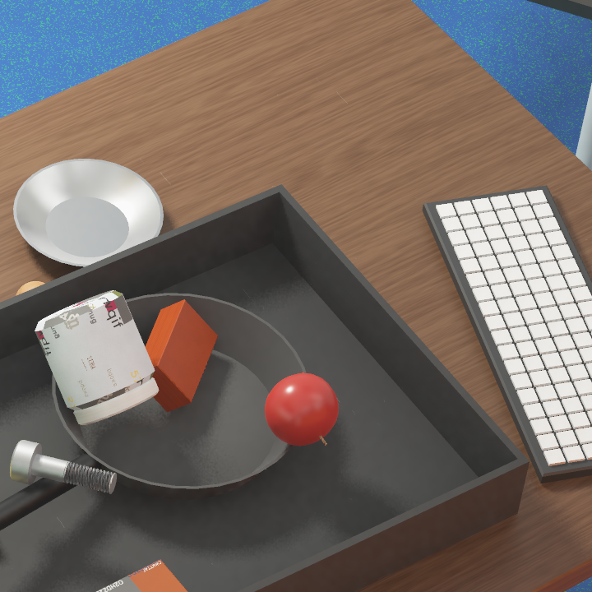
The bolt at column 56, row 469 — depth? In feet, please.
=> It's 10.1 ft away.
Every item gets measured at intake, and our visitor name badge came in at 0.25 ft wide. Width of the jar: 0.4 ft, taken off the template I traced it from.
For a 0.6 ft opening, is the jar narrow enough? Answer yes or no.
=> Yes
